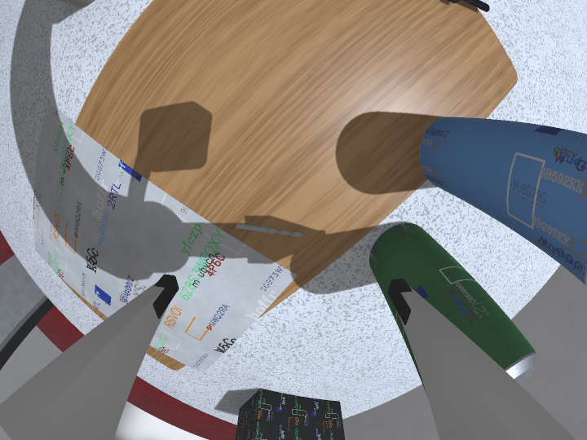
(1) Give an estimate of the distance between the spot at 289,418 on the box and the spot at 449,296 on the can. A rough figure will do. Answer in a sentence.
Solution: I get 11 inches.
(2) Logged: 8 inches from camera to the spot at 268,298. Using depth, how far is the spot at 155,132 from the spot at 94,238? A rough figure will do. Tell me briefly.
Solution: Straight line: 5 inches.
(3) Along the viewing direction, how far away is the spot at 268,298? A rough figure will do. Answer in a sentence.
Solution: The stated value is 8 inches.
